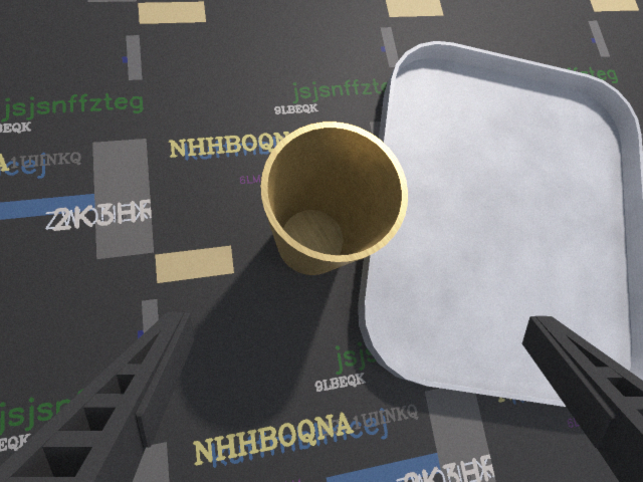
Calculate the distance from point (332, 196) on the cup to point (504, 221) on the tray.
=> Around 5.5 in, point to point.
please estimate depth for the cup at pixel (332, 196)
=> Roughly 10.4 in from the viewpoint.
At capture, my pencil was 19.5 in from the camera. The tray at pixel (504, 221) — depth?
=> Roughly 12.1 in from the viewpoint.
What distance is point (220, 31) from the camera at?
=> 12.5 in, roughly.
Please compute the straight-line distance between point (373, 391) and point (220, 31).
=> approx 11.4 in
